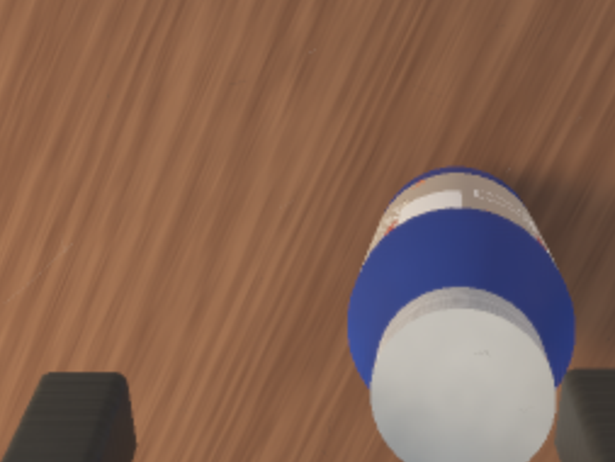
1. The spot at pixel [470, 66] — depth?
24.5 centimeters
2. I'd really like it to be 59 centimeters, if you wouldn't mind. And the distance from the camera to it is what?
24.5 centimeters
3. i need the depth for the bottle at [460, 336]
14 centimeters
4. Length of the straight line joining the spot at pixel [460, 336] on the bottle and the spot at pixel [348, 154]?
12.3 centimeters
